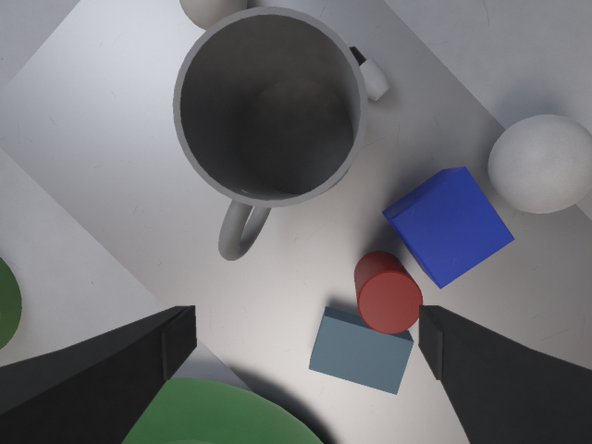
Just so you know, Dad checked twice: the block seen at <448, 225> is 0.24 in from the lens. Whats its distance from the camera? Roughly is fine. That 0.24 in doesn't fit this picture. I'd estimate 8 in.
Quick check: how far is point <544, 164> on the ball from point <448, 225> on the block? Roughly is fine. 2 in
